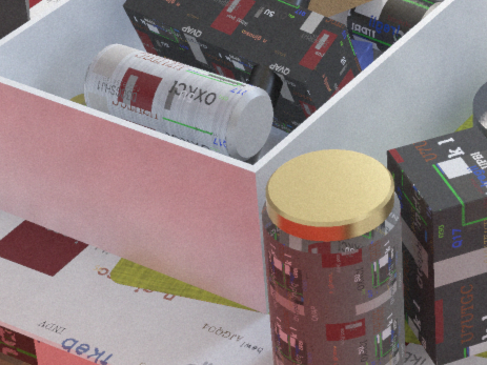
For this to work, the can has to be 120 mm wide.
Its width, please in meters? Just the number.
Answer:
0.05
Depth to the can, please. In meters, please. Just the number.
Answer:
1.28
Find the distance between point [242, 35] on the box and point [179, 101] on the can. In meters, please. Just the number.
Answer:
0.11
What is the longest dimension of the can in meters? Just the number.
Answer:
0.14
